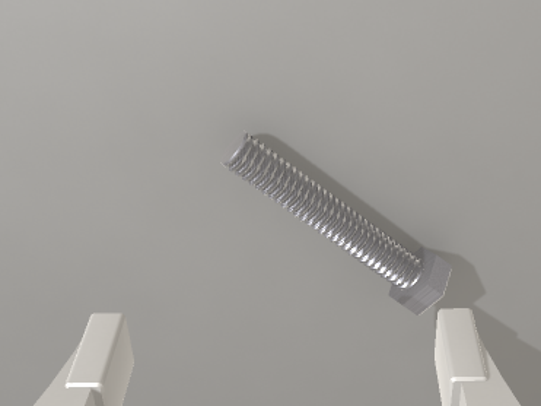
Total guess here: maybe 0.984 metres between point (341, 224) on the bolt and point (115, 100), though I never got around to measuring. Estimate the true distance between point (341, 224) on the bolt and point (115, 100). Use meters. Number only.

0.072

